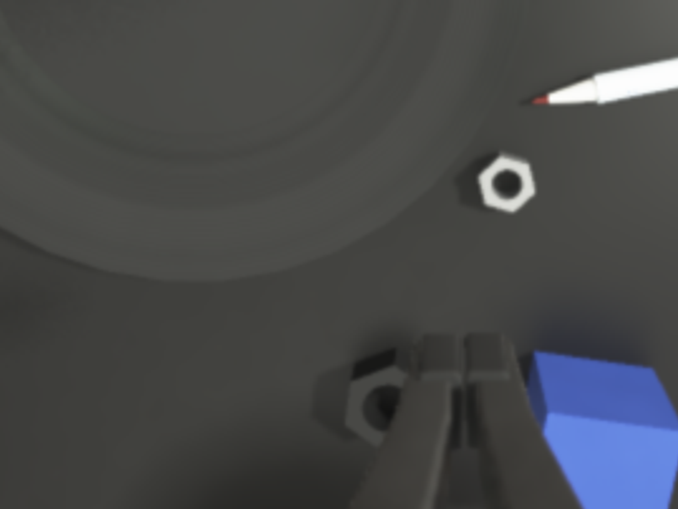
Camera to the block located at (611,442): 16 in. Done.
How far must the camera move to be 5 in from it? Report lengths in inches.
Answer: 11 in.
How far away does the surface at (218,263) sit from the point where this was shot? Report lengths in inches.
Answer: 17.6 in.
